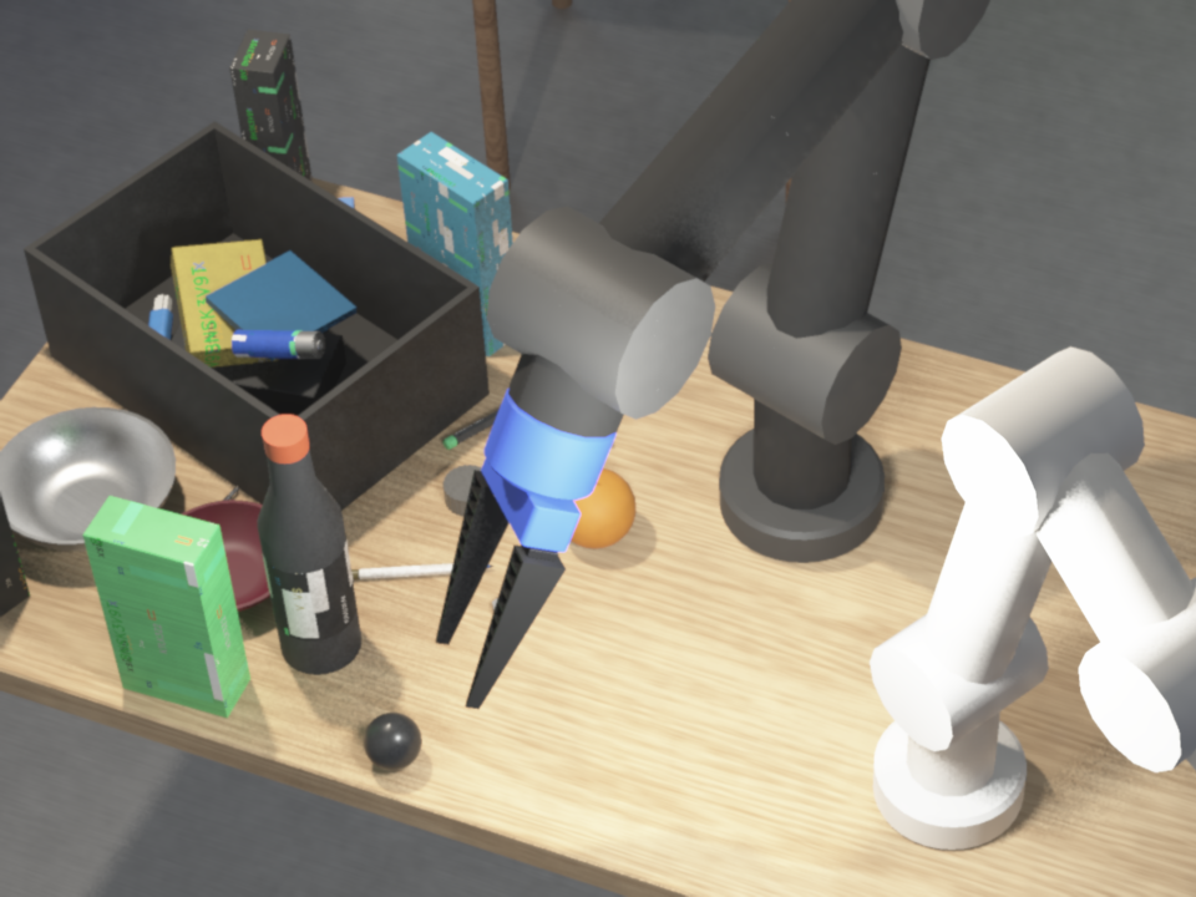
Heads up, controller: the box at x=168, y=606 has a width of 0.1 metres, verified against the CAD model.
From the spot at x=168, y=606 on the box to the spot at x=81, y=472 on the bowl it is 0.29 metres.
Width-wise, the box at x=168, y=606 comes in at 0.1 metres.
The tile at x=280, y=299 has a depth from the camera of 2.28 metres.
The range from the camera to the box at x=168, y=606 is 2.02 metres.
